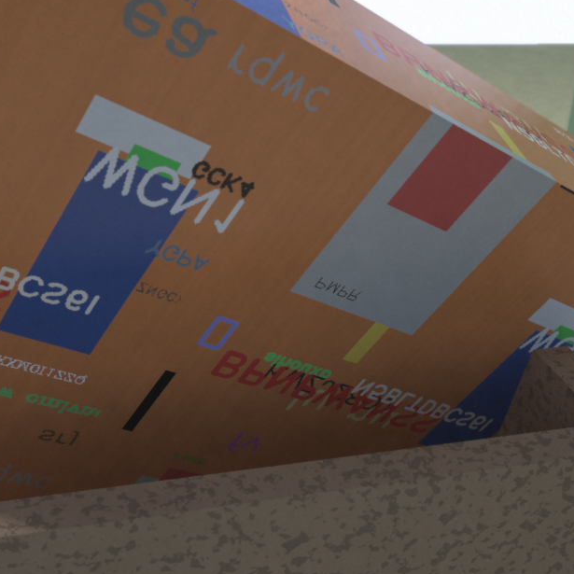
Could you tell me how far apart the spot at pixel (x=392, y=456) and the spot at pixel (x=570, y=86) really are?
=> roughly 416.7 centimetres
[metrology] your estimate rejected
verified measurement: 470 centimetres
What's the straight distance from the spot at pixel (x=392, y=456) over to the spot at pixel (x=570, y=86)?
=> 470 centimetres
